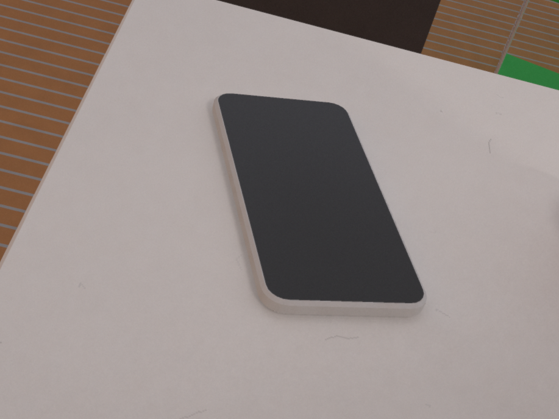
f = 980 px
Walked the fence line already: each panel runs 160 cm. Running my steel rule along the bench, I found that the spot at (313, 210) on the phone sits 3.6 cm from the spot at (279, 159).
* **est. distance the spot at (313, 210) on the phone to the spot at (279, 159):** 3.6 cm
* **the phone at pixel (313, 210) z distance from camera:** 42.2 cm
